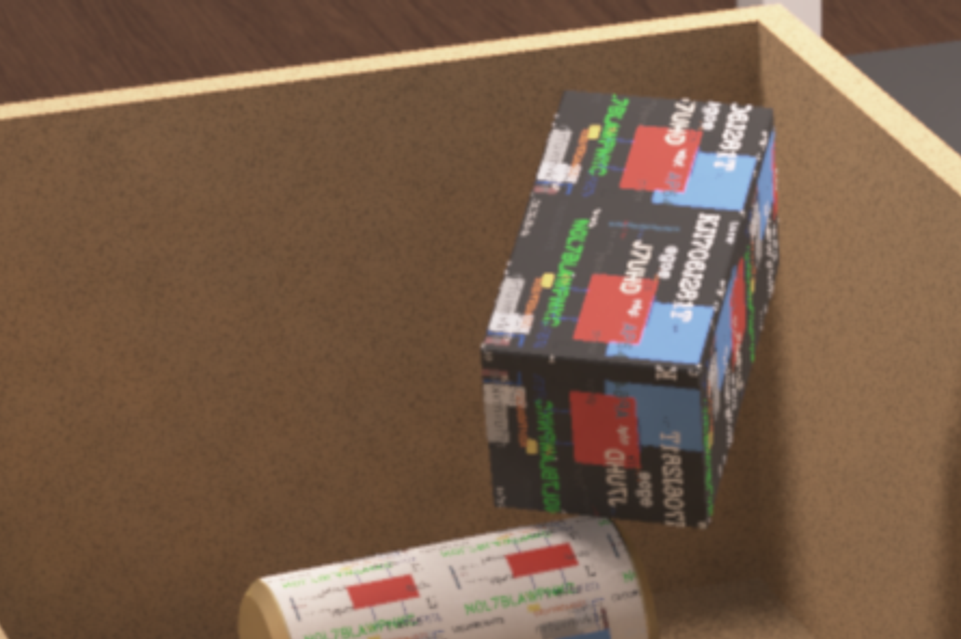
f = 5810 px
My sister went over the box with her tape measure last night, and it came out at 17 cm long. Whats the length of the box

17 cm.

